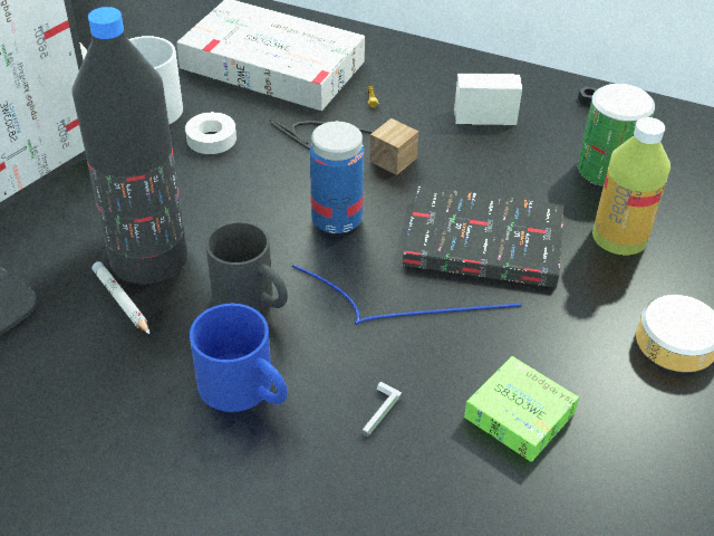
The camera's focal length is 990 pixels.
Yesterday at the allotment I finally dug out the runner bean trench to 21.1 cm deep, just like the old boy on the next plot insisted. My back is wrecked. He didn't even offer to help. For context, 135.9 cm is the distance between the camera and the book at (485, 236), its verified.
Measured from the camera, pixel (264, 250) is 123.3 cm away.
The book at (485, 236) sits 135.9 cm from the camera.
